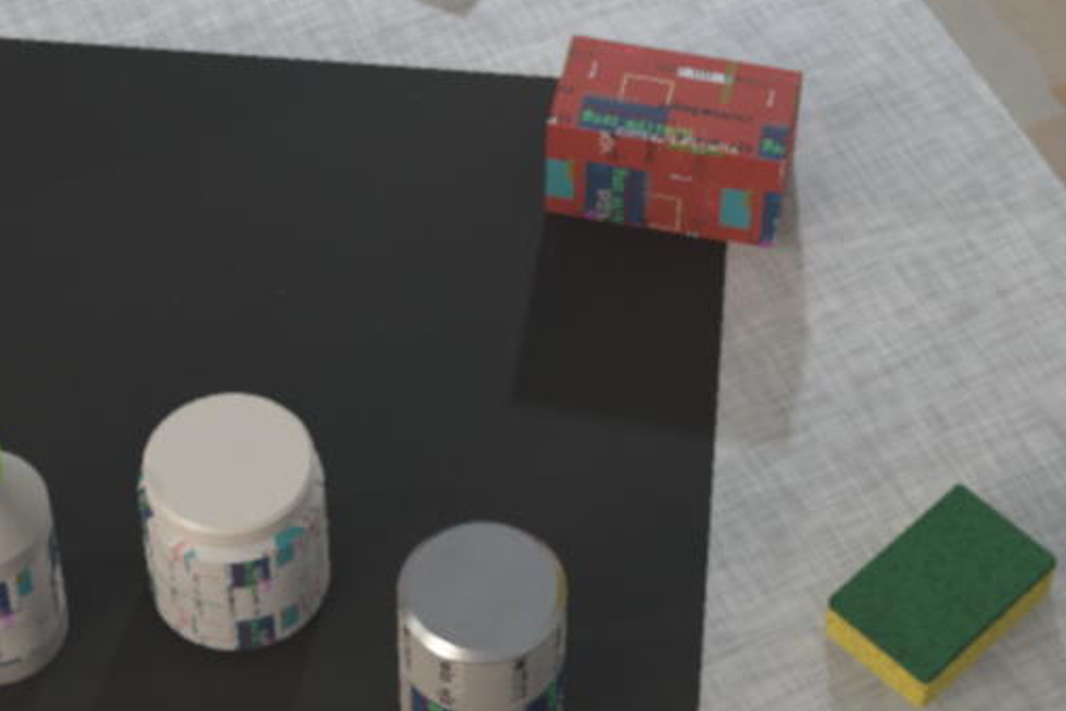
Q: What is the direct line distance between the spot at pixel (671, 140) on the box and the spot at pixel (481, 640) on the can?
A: About 0.34 m.
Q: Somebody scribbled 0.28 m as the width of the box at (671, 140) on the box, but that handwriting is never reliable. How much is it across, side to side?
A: About 0.12 m.
